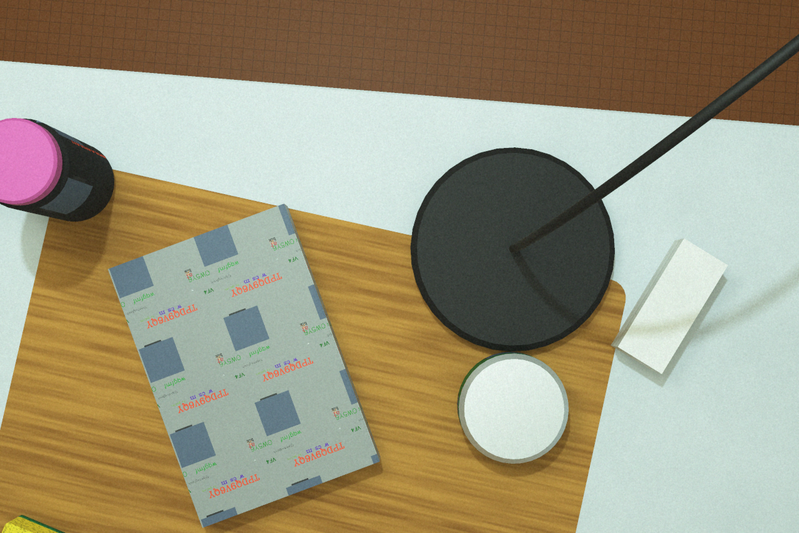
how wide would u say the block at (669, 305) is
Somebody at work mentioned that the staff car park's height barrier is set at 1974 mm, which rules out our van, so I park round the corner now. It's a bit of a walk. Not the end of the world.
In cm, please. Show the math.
Depth: about 86.0 cm
Edges: (644, 290), (694, 320)
Apparent size = sqrt((694 - 644)^2 + (320 - 290)^2) = 58 px
Focal length: about 1100 px
Actual size = depth * apparent size / focal length = 86.0 * 58 / 1100 = 4.5 cm
